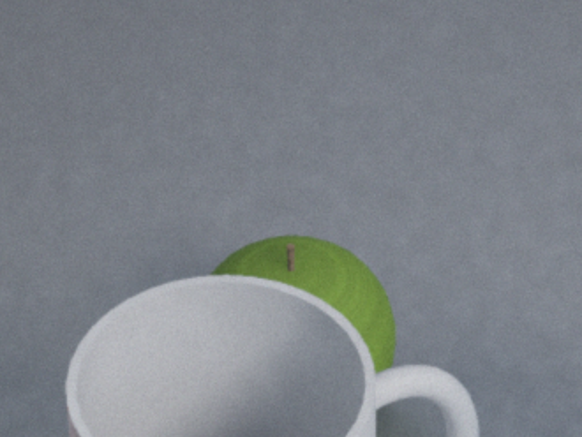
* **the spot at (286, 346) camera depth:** 112.8 centimeters
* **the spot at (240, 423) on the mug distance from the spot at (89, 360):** 7.7 centimeters
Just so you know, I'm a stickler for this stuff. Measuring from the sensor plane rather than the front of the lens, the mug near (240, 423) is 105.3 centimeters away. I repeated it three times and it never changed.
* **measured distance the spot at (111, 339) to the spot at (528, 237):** 20.8 centimeters
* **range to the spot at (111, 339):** 100.8 centimeters
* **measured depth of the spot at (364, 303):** 108.1 centimeters
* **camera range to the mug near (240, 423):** 105.3 centimeters
